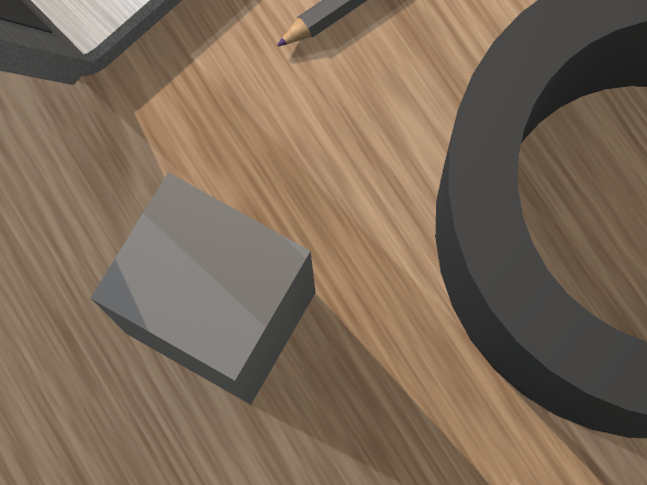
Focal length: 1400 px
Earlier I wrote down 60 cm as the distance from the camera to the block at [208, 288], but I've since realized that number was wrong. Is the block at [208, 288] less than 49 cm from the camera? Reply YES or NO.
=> YES
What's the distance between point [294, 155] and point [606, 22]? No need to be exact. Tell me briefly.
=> About 9 cm.
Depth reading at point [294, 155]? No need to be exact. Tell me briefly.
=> Around 36 cm.
